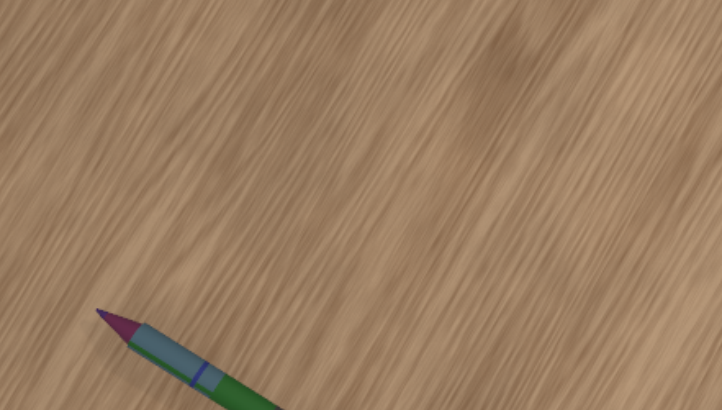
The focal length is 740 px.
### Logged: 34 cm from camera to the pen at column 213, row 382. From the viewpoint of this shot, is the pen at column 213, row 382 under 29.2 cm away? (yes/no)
No.

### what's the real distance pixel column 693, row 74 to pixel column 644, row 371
14.9 cm.

